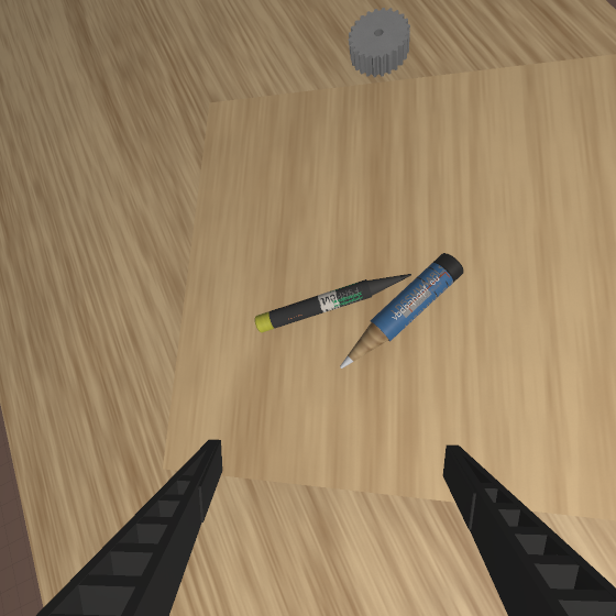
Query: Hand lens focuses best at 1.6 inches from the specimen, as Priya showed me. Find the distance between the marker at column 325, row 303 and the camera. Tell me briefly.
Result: Close to 9.8 inches.
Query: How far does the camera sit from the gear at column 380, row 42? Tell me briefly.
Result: Looks like 11 inches.
